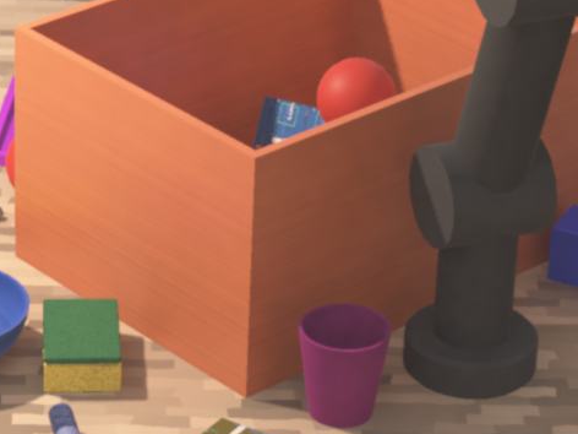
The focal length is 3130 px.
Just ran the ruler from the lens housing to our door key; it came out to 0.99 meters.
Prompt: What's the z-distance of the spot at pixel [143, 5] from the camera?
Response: approx. 2.71 meters

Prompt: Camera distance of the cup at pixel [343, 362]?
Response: approx. 2.47 meters

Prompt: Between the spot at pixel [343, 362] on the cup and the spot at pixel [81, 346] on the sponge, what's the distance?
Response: approx. 0.22 meters

